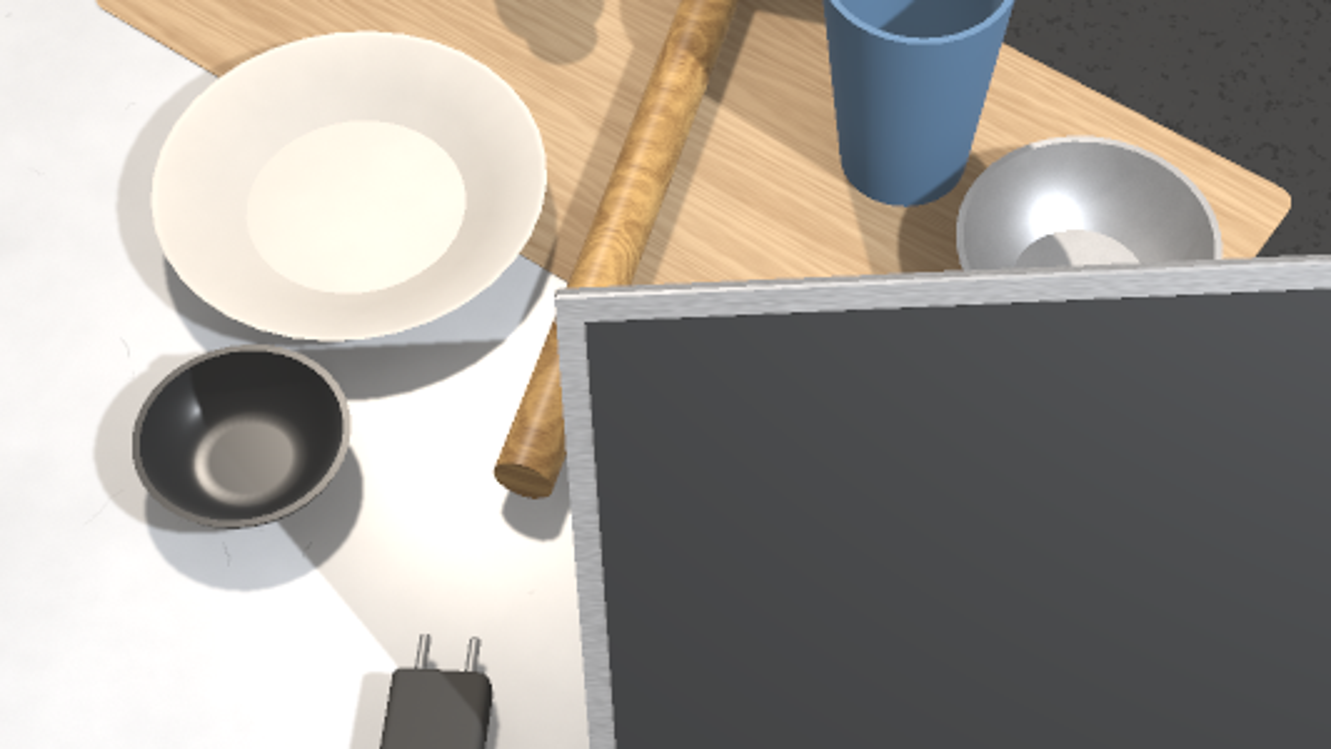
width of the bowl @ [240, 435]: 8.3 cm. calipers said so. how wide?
8.3 cm

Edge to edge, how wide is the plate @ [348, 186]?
16.3 cm

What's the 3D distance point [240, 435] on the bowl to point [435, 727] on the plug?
16.3 cm

